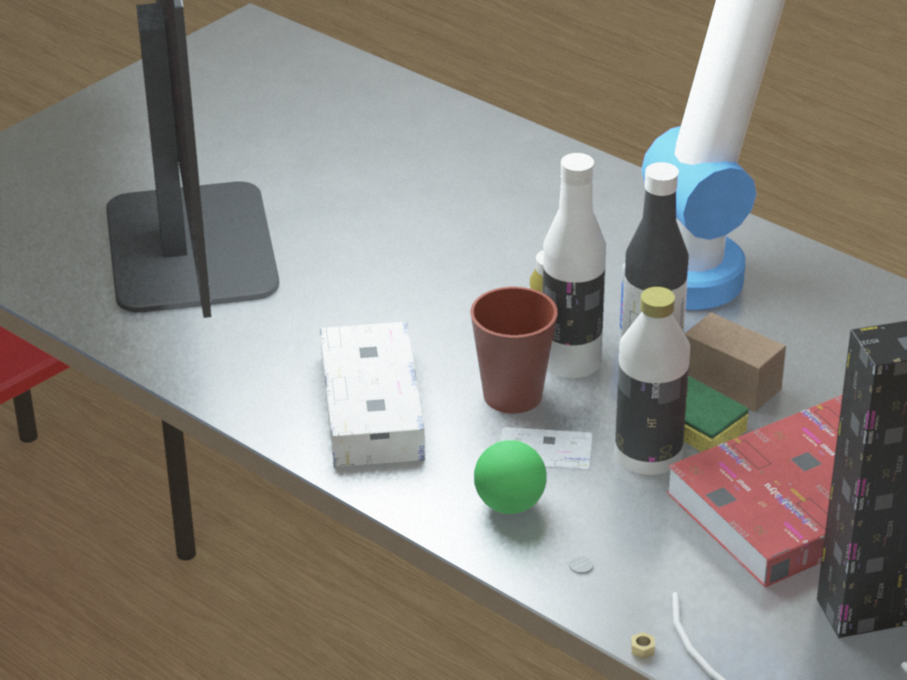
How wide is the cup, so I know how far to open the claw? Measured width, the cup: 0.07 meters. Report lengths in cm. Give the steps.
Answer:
Actual size ≈ 7.0 cm (from the question)
No estimate is needed, so the answer is 7.0 cm.
